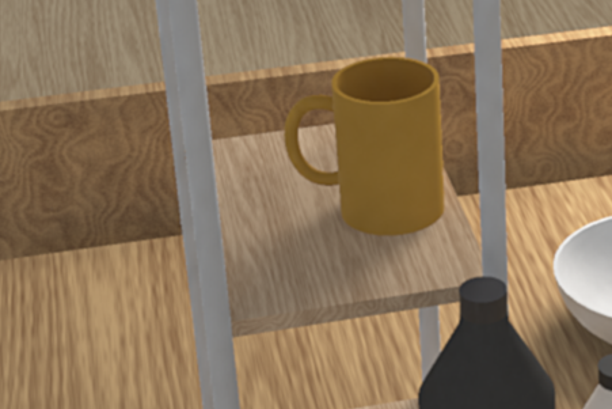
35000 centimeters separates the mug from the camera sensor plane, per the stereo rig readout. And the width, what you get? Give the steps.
35000 centimeters can't be right, so I'll go by the picture.
Distance ≈ 126.5 cm
Opposite edges: (287, 151), (442, 144)
Apparent size = √((442 - 287)² + (151 - 144)²) = 155 px
Focal length ≈ 1840 px
Physical size = distance · apparent size / focal length = 126.5 · 155 / 1840 = 10.7 cm
